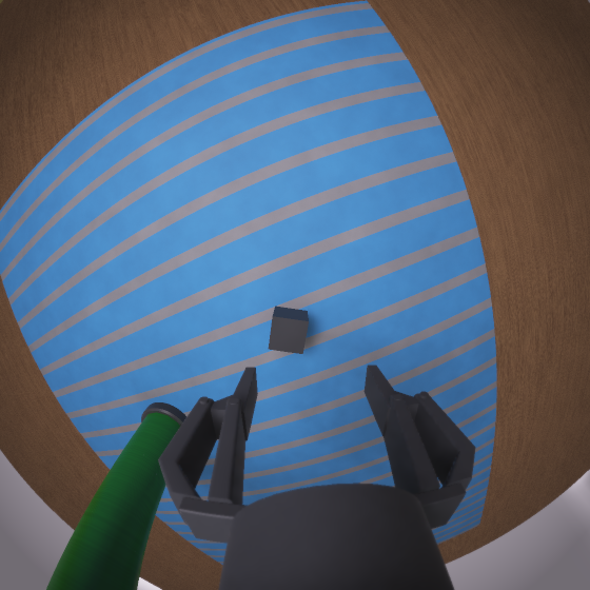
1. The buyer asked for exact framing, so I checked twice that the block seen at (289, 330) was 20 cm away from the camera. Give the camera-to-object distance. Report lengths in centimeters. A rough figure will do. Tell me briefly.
According to the information above, 20 cm.
